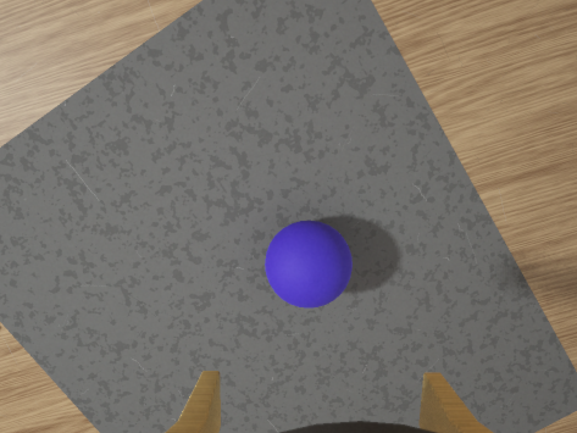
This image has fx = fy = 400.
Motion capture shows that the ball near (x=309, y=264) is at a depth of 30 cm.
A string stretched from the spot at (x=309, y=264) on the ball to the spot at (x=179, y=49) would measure 20 cm.
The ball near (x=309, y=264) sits 30 cm from the camera.
